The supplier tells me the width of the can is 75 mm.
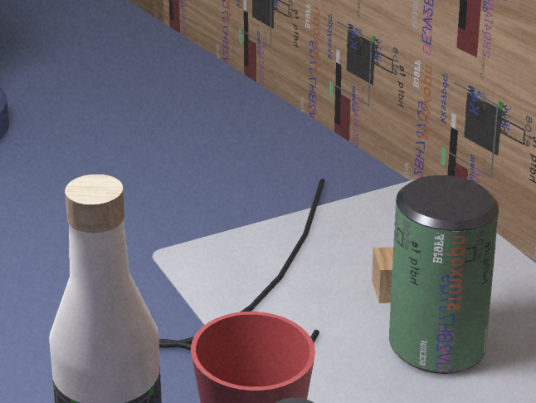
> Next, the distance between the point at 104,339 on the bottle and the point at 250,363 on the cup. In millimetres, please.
I get 194 mm.
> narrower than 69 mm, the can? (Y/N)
N.
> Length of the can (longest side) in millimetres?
It's 156 mm long.
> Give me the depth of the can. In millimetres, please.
931 mm.
